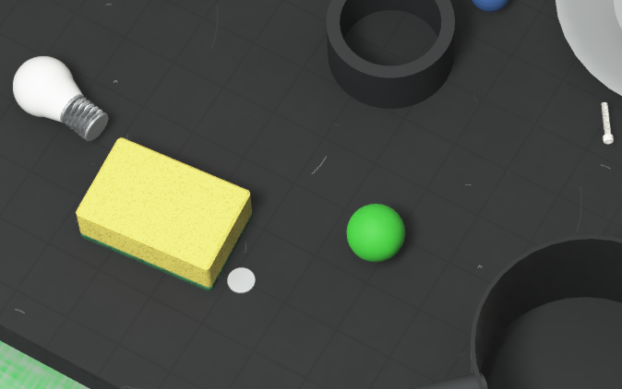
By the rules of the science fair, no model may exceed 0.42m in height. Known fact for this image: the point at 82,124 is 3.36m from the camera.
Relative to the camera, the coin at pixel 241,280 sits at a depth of 3.32m.
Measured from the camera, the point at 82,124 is 3.36m away.
